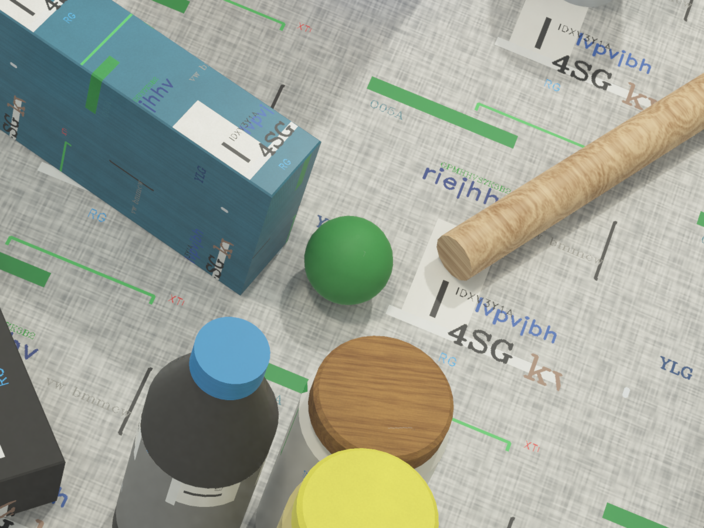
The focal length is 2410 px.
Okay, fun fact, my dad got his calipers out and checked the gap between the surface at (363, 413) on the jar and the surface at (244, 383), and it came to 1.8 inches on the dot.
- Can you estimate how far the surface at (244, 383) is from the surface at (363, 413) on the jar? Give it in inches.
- Based on your figure, 1.8 inches.
